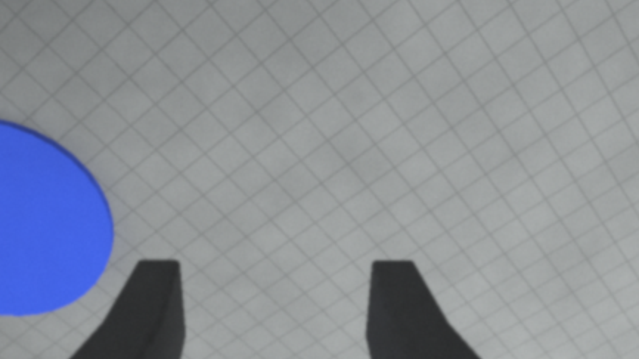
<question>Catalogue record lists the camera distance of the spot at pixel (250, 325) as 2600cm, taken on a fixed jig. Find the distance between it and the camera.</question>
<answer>That 2600cm doesn't fit this picture. I'd estimate 23.5cm.</answer>
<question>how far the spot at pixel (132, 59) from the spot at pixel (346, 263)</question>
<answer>11.5cm</answer>
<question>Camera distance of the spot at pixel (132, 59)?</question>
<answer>17.5cm</answer>
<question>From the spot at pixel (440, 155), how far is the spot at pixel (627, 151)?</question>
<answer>7.1cm</answer>
